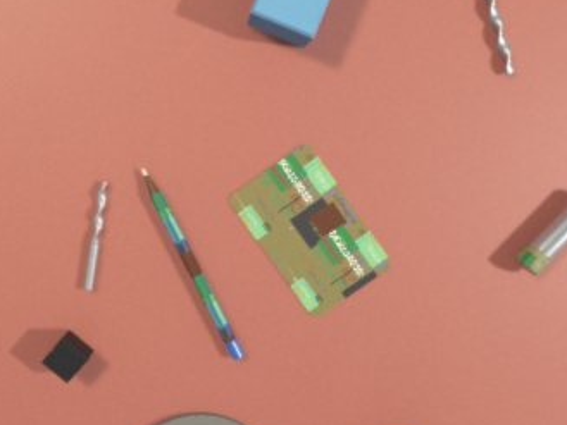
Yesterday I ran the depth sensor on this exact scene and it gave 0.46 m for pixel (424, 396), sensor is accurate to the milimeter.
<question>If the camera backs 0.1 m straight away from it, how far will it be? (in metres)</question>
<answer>0.56 m</answer>
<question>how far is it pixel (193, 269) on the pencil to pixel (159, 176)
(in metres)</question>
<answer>0.07 m</answer>
